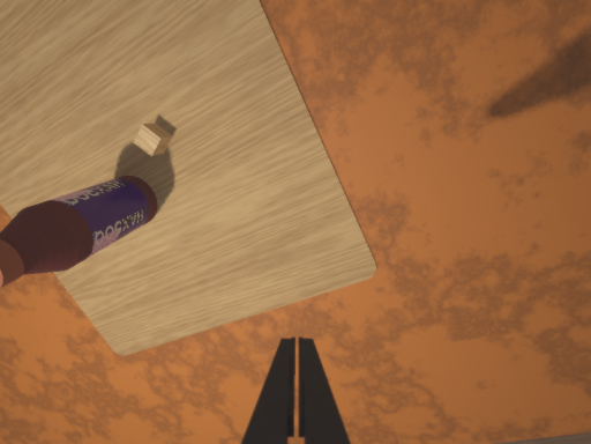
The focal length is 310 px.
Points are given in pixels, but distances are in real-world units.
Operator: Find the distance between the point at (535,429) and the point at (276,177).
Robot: 387mm
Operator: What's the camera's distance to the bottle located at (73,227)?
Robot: 222mm
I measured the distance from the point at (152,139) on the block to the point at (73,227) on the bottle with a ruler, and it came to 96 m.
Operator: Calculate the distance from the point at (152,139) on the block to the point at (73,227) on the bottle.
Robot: It looks closer to 96mm, so I'd double-check that 96 m.
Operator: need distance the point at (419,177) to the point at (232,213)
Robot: 174mm
